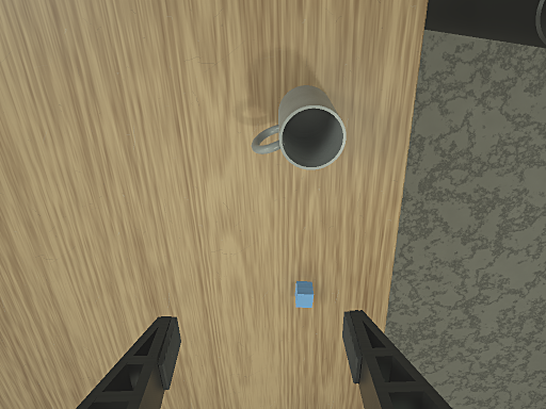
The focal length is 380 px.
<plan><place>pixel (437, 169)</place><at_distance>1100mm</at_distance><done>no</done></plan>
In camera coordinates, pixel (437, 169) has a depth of 1207mm.
